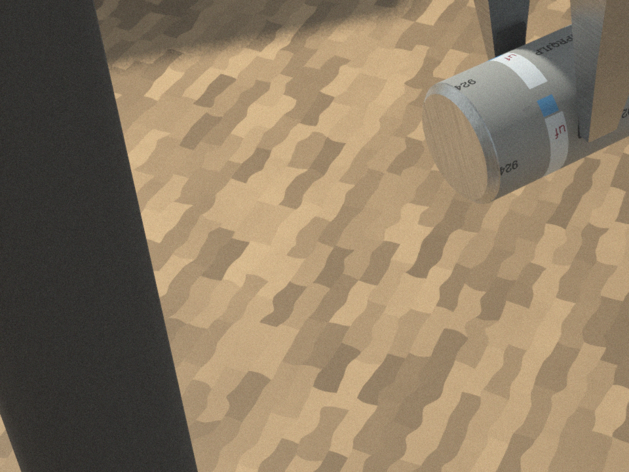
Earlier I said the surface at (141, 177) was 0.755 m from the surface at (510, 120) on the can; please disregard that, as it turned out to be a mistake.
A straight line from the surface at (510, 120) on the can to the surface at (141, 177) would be 0.573 m long.
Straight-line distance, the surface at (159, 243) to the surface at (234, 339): 0.126 m.
